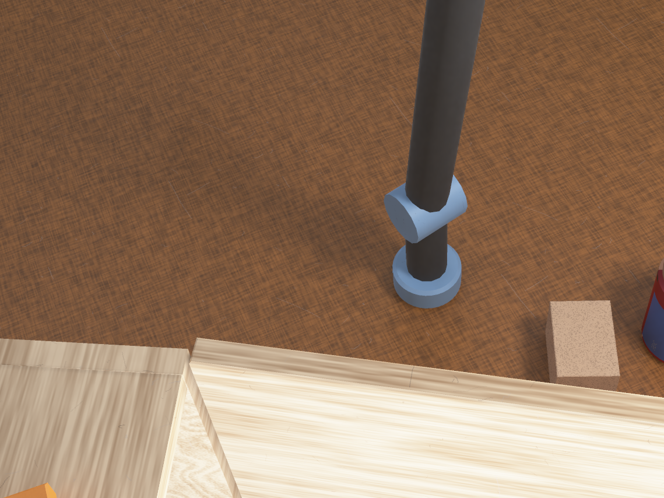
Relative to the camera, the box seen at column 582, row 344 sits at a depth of 1147 mm.
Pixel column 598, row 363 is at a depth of 1134 mm.
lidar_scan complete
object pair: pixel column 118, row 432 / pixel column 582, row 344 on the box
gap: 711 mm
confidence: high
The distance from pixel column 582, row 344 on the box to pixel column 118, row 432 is 711 mm.
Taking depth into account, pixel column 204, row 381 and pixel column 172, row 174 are 867 mm apart.
